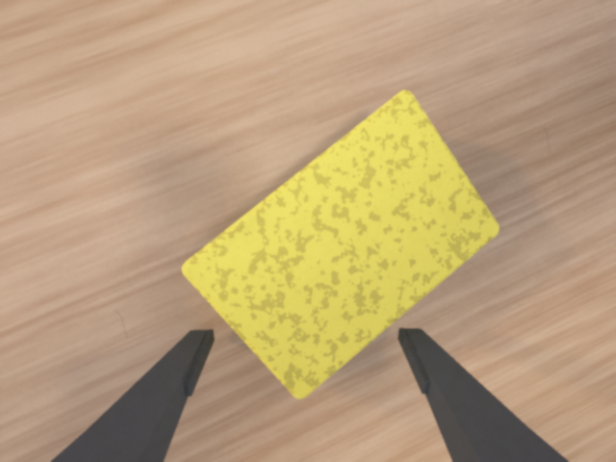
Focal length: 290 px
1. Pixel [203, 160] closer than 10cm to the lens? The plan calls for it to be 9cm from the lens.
No.
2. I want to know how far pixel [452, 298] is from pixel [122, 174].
~16cm.
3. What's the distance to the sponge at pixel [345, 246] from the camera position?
~10cm.
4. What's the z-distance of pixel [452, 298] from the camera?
~14cm.
